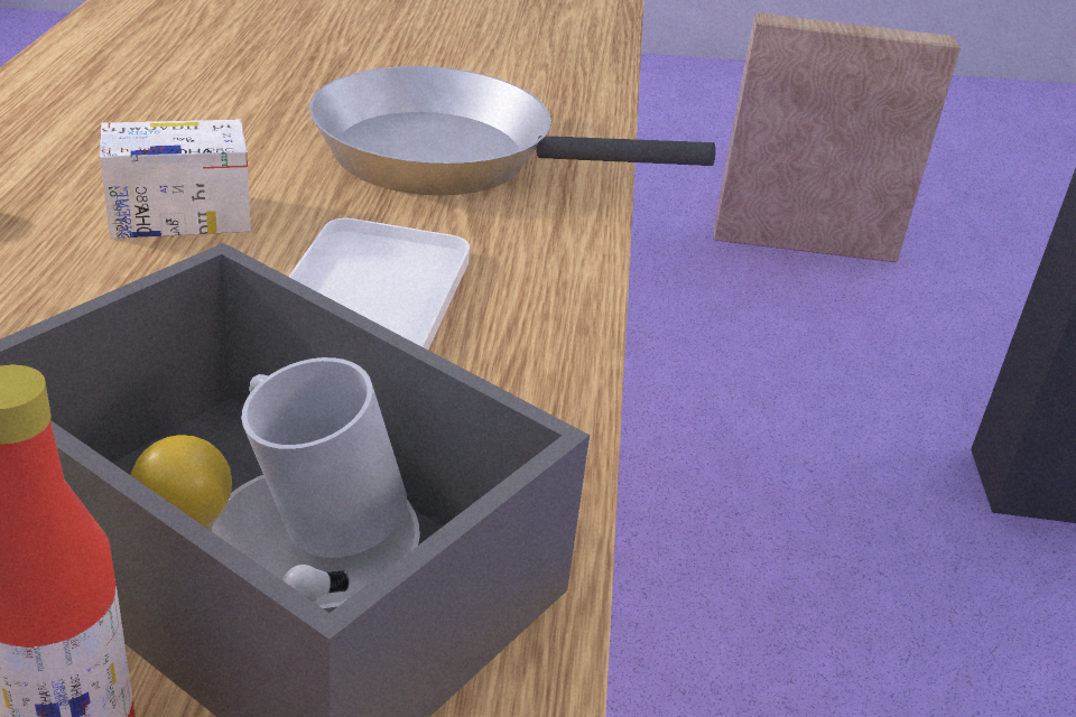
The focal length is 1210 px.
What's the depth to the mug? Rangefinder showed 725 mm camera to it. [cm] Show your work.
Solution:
Depth = 72.5 cm, as given
Answer: 72.5 cm
